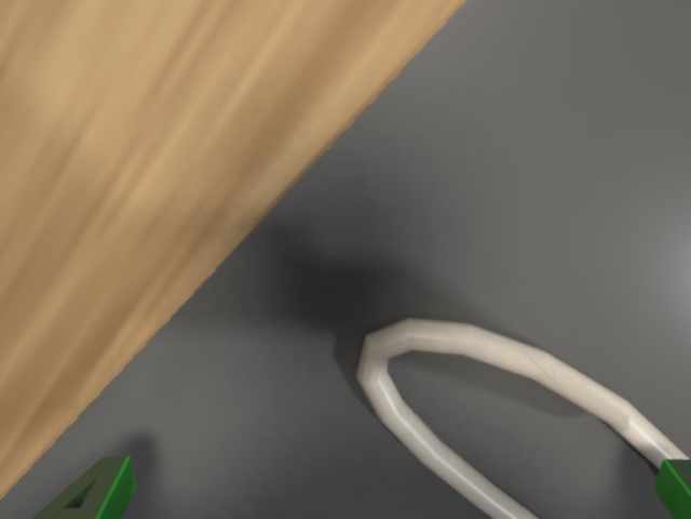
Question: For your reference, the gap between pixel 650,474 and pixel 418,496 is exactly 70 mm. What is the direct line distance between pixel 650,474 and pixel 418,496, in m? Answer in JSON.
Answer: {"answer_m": 0.07}

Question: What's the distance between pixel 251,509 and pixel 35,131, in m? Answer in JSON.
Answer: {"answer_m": 0.122}

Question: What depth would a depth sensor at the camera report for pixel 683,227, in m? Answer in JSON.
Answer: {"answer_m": 0.128}

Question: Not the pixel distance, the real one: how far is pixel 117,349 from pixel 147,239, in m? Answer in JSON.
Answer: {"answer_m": 0.034}

